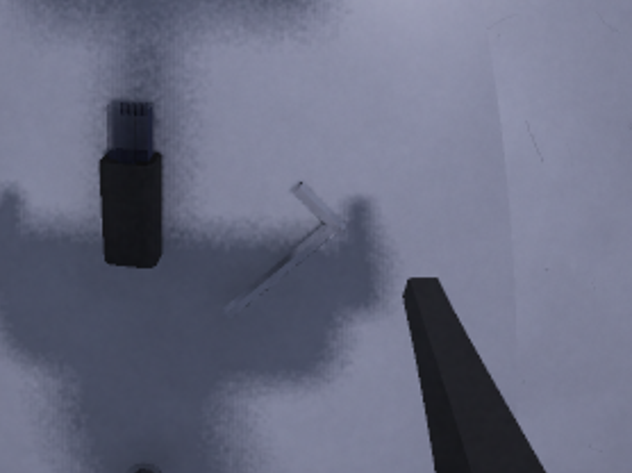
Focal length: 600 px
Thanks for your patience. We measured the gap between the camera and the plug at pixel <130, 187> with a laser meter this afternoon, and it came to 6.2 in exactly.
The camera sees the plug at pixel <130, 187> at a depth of 6.2 in.
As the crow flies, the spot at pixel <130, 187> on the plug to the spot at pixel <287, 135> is 1.8 in.
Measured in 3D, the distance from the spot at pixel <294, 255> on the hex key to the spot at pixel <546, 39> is 3.8 in.
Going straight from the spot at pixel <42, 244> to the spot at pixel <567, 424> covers 8.1 in.
